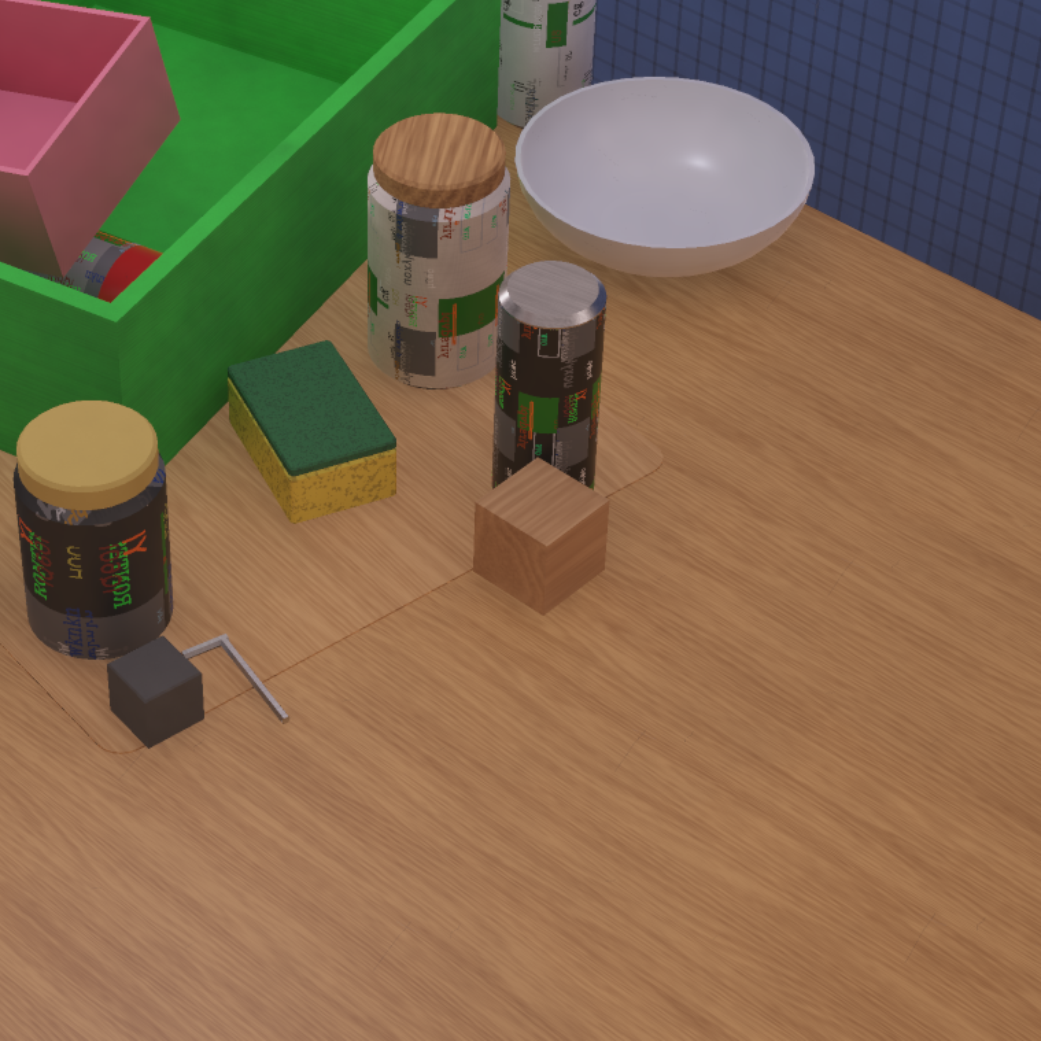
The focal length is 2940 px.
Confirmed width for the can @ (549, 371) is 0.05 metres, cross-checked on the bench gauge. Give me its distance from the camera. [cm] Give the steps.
Actual size ≈ 5.0 cm (your figure)
Edge pixels: (495, 373), (599, 377)
Apparent size = √((599 - 495)² + (377 - 373)²) = 104 px
Depth = focal length · actual size / apparent size = 2940 · 5.0 / 104 = 141.3 cm
